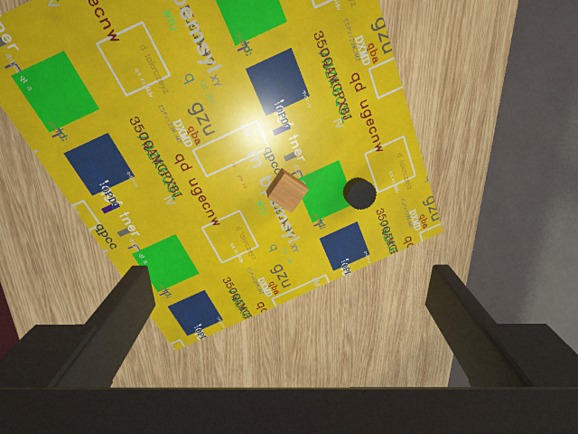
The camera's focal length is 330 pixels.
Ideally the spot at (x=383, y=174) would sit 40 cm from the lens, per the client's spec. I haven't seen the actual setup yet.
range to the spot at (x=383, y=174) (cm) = 38
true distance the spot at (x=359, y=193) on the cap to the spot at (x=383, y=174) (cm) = 4.3
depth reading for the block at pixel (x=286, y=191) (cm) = 34.1
